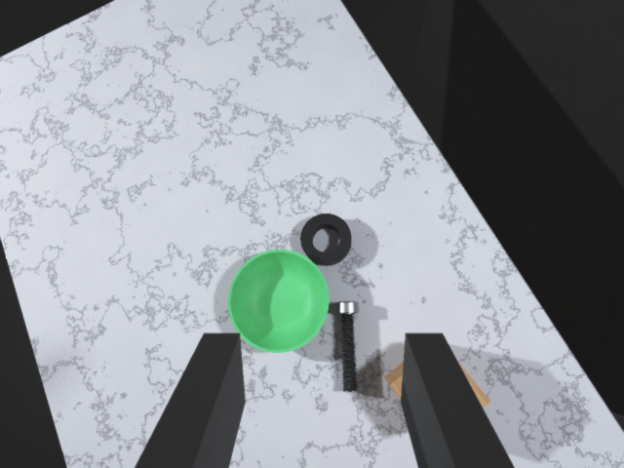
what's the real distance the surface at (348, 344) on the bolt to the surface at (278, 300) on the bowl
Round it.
9 cm

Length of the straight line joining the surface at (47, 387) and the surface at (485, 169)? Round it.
101 cm

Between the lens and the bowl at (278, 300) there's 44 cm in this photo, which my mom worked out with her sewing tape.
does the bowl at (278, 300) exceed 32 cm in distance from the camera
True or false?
True

